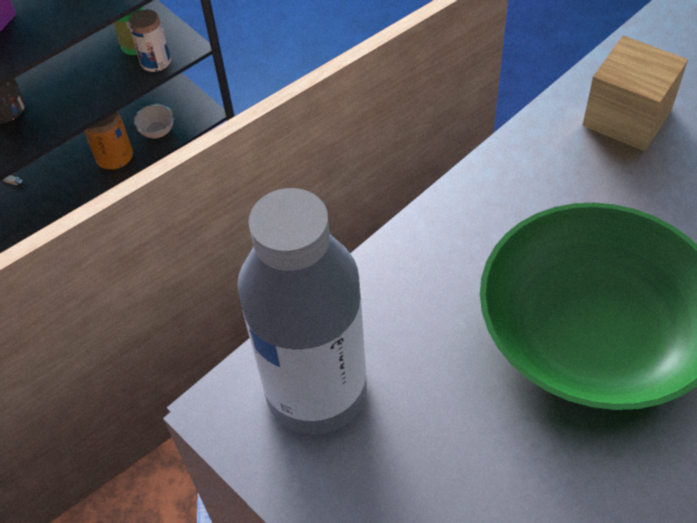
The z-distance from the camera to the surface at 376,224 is 148.6 centimeters.
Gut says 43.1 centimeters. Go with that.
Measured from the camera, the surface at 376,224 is 148.6 centimeters away.
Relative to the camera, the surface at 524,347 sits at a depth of 46.5 centimeters.
